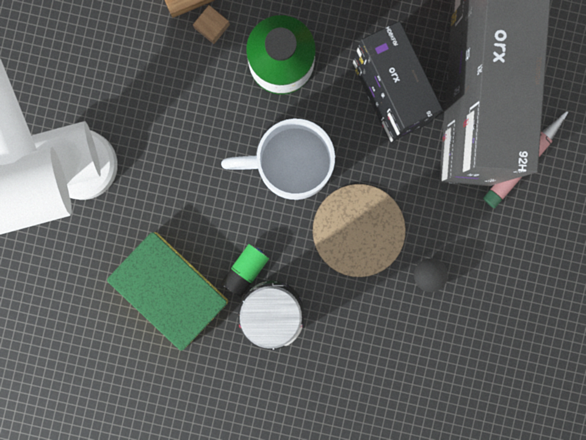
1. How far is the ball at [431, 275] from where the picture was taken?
1.46m
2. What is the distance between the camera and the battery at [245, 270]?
1.47m
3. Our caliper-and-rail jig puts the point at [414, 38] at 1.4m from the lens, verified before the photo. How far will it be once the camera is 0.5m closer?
0.9m
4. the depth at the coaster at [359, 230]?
1.39m
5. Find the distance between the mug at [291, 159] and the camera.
1.39m
